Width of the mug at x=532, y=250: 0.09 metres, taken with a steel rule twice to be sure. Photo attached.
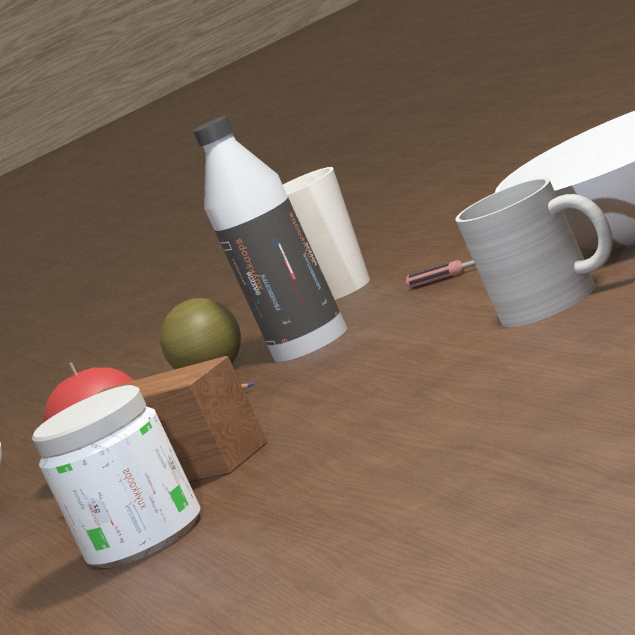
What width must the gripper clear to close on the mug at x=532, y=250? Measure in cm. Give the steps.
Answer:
Real size = 9.0 cm (from the question)
No estimate is needed, so the answer is 9.0 cm.
